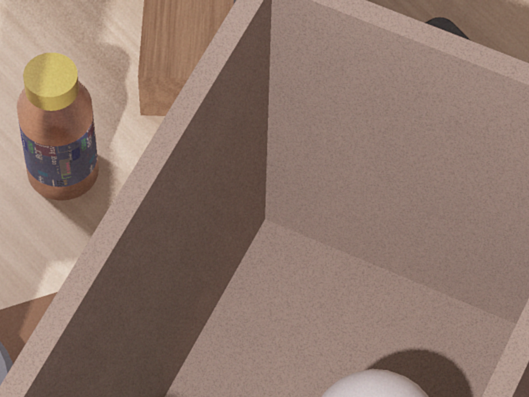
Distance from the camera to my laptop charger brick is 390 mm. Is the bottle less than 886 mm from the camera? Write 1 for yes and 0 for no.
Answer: 0
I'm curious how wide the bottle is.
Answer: Maybe 42 mm.
